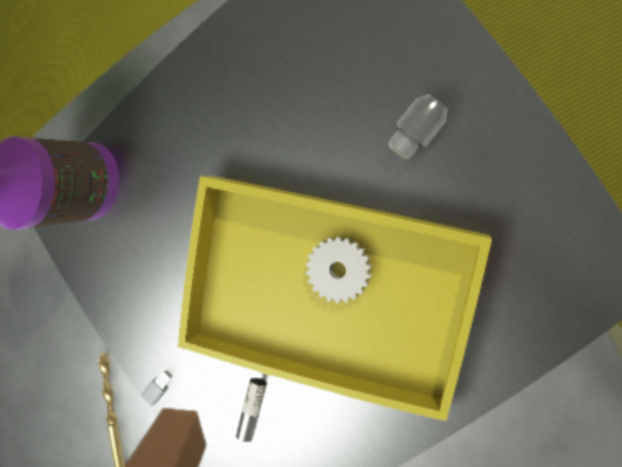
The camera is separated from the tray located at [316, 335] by 374 mm.
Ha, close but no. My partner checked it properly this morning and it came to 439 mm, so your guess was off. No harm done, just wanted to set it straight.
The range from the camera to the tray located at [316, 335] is 439 mm.
